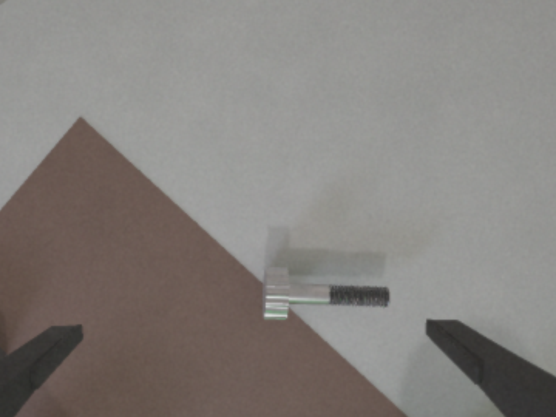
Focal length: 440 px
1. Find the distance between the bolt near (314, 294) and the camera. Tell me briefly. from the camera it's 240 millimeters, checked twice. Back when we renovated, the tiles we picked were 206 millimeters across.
240 millimeters.
